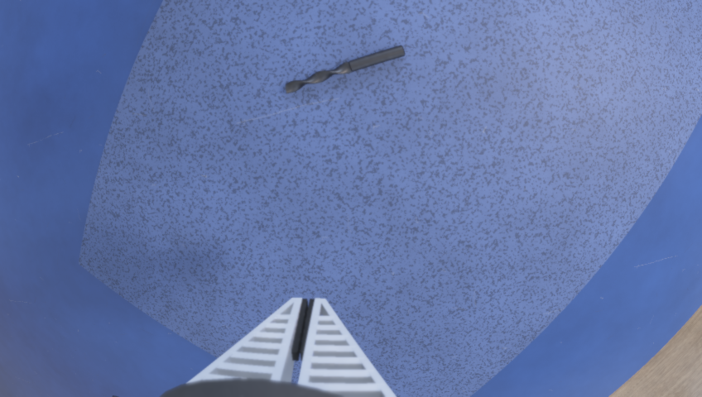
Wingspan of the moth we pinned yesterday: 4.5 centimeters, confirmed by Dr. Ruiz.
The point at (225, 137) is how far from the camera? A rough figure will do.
about 21 centimeters
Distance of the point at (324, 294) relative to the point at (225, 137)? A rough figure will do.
about 12 centimeters
